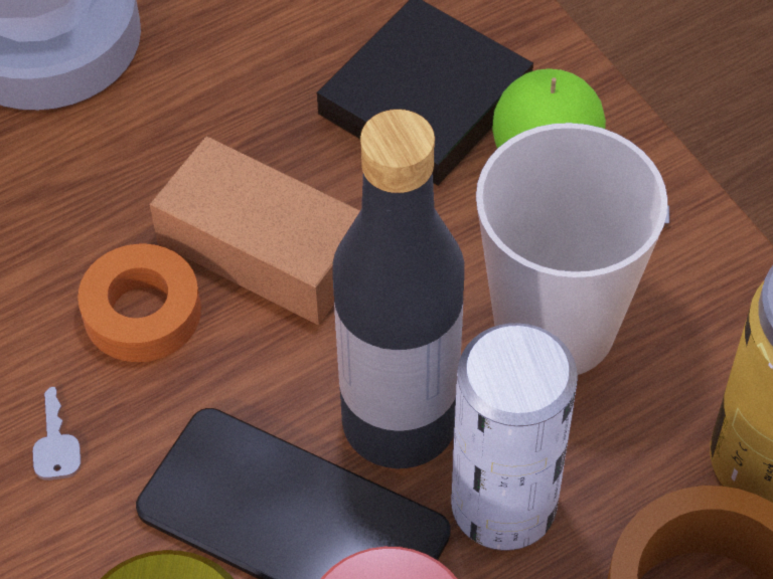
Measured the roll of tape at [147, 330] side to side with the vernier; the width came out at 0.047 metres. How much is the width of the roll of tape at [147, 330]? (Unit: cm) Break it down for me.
Real size = 4.7 cm (your figure)
There's nothing to calculate: the width is 4.7 cm.
